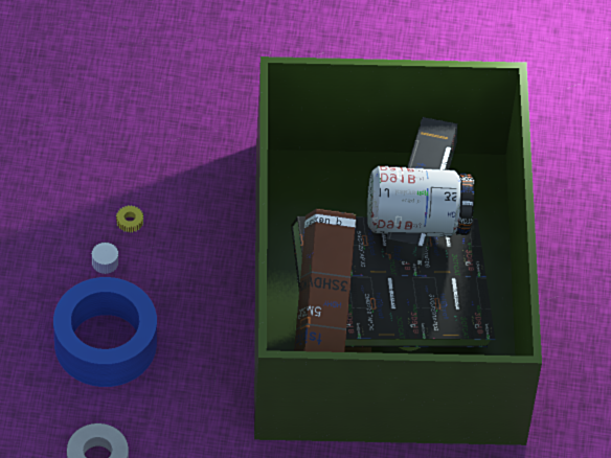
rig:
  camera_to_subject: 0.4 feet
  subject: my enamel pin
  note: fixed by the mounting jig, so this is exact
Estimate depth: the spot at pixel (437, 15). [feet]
~12.9 feet
